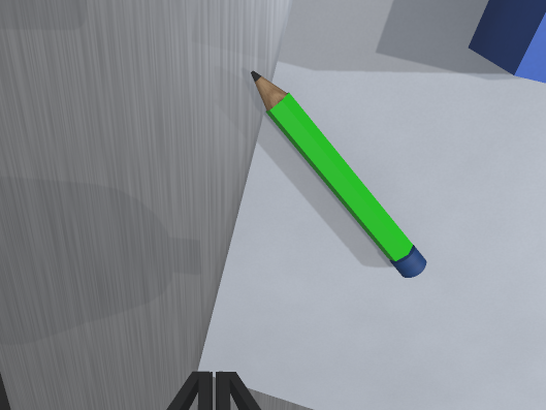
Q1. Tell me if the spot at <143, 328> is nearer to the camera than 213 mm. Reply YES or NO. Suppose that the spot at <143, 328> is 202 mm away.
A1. YES

